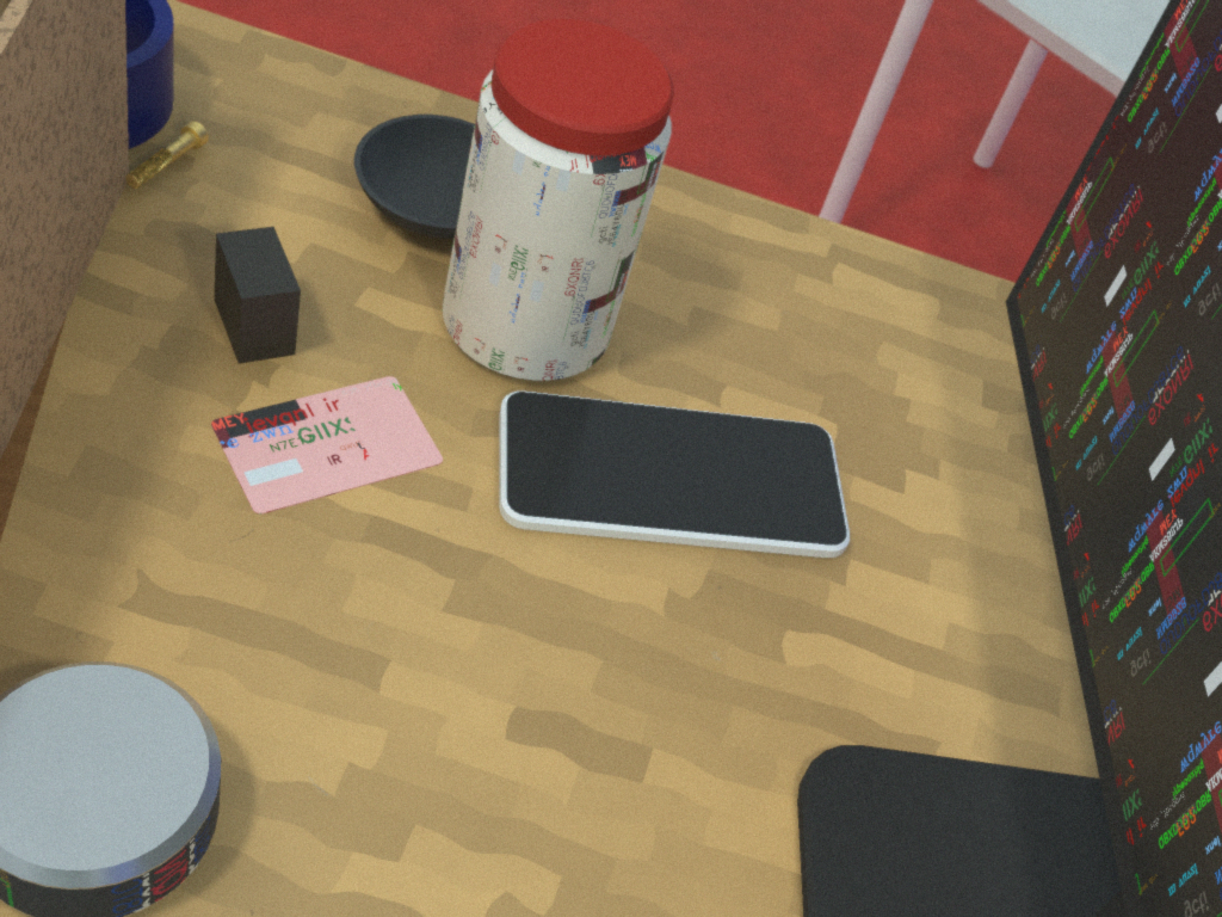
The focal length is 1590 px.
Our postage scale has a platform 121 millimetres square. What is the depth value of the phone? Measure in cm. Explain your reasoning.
Physical size: about 15.5 cm
Edge pixels: (500, 458), (841, 490)
Apparent size = sqrt((841 - 500)^2 + (490 - 458)^2) = 342 px
Distance from the camera = focal length * physical size / apparent size = 1590 * 15.5 / 342 = 72.1 cm
